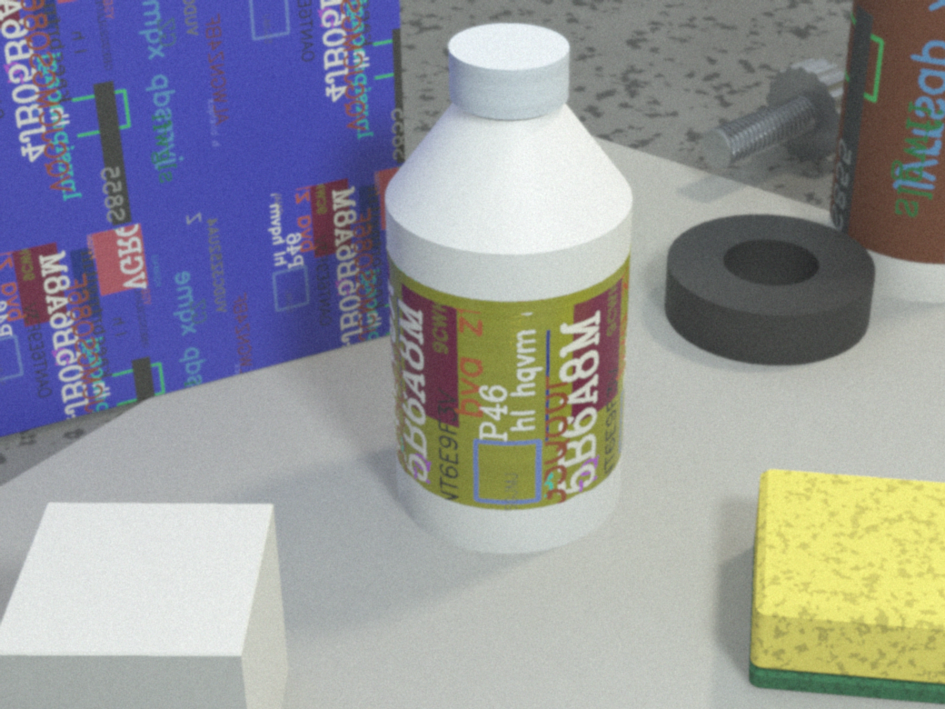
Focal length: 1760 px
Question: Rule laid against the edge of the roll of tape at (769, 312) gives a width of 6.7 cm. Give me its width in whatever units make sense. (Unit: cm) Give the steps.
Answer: Actual span ≈ 6.7 cm (as stated)
So the width is 6.7 cm.
